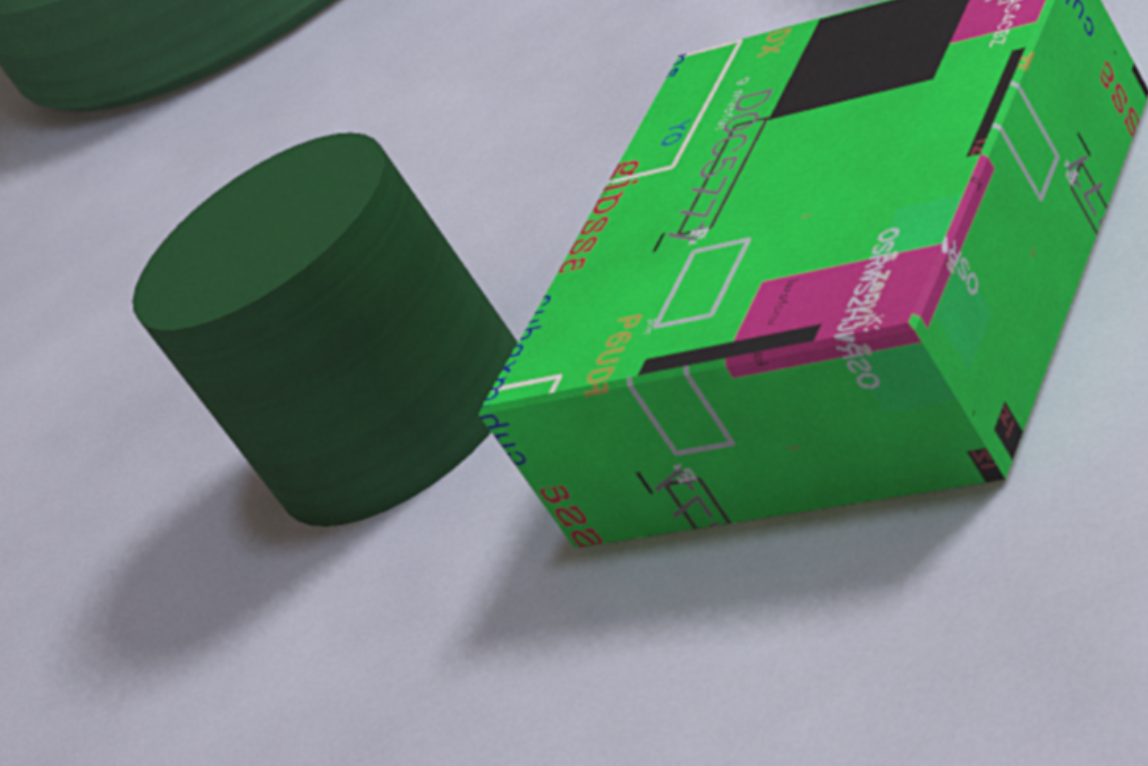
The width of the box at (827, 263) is 8.9 cm.
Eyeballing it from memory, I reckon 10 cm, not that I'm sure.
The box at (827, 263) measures 8.9 cm across.
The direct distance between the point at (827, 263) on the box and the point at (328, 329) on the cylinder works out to 9 cm.
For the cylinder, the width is 4.6 cm.
